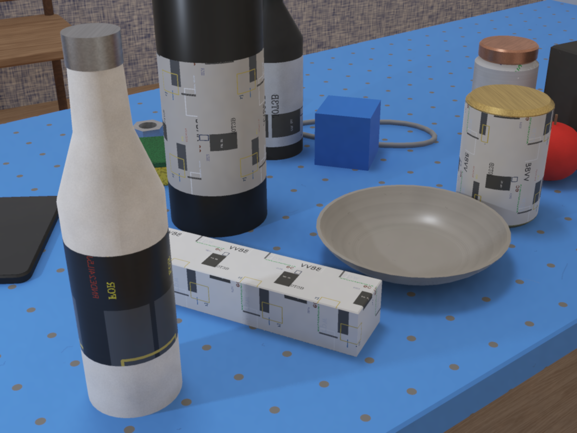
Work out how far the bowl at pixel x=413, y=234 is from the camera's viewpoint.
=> 67 centimetres
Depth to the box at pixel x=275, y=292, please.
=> 53.5 centimetres
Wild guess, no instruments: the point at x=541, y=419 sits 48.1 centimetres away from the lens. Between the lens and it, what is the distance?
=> 146.6 centimetres
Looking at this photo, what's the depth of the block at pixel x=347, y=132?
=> 78.3 centimetres
